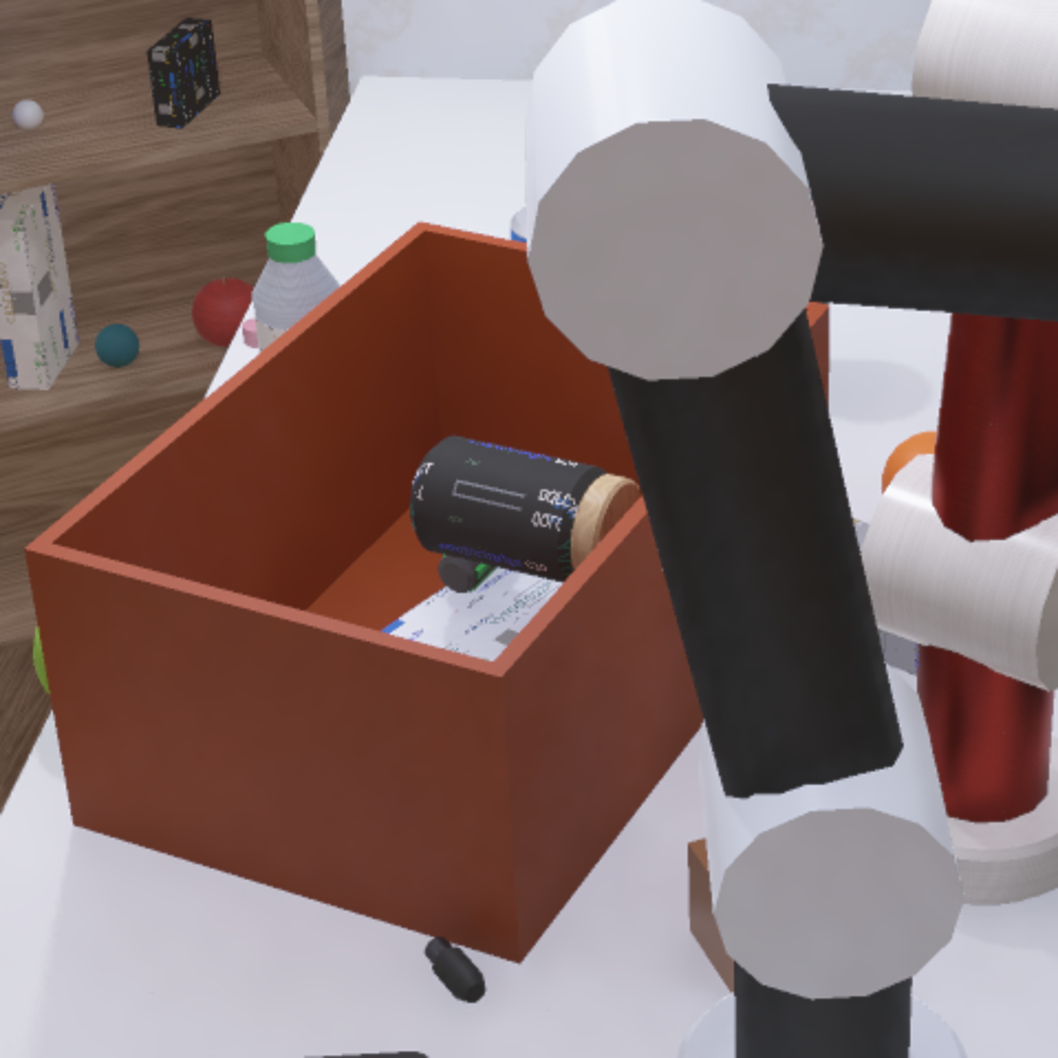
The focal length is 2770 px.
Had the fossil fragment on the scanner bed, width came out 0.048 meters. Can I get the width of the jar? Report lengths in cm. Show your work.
Distance from the camera ≈ 141.9 cm
Endpoints: (508, 570), (535, 454)
Span in the image = √((535 - 508)² + (570 - 454)²) = 119 px
Real span = distance from the camera · span in the image / focal length = 141.9 · 119 / 2770 = 6.1 cm
